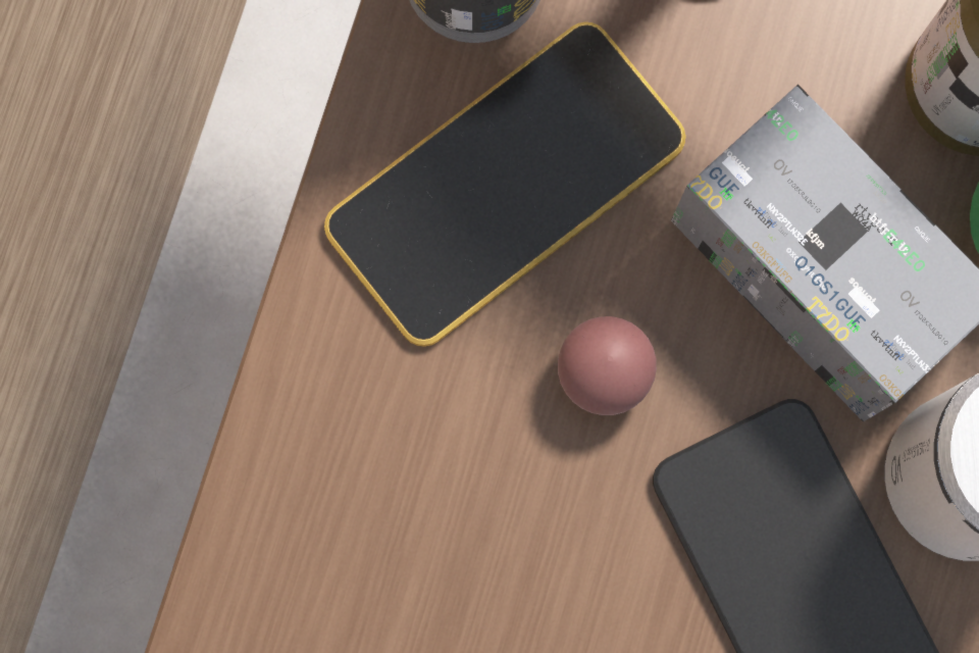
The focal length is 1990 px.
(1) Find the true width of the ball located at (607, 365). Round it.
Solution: 4cm
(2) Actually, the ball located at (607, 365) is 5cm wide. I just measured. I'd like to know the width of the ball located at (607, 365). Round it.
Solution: 5cm
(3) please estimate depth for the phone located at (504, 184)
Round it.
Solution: 106cm
